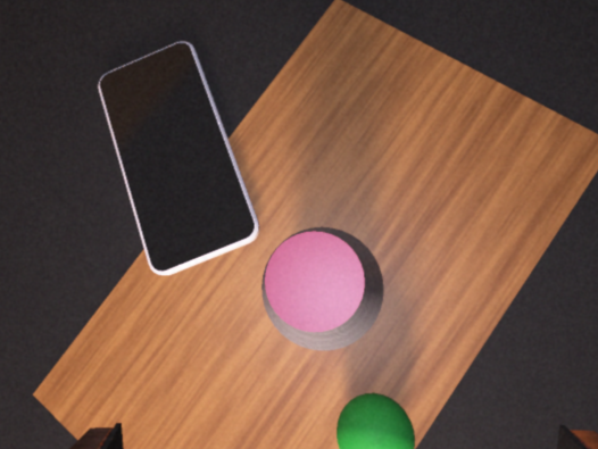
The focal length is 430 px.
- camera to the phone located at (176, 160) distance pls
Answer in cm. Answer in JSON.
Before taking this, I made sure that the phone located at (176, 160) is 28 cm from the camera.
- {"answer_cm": 28}
